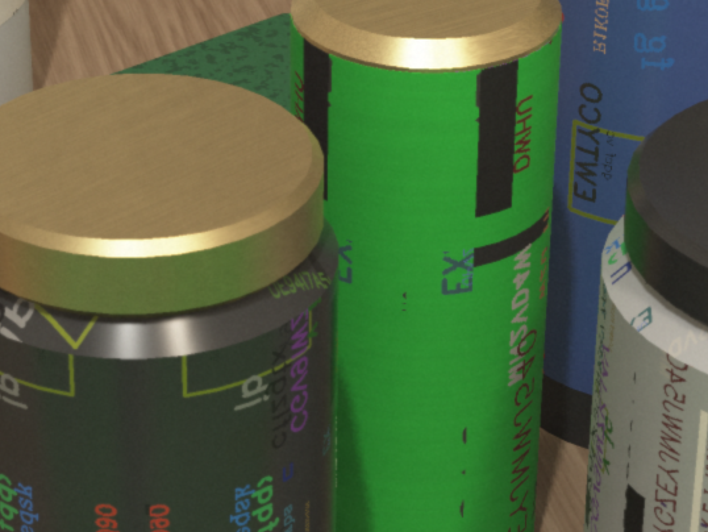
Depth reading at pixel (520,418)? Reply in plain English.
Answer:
Roughly 59 centimetres.
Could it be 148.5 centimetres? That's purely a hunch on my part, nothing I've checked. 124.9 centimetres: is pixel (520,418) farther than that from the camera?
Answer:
nope
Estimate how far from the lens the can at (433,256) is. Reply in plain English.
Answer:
55.9 centimetres or so.
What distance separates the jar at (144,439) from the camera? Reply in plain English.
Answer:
That's 48.5 centimetres.
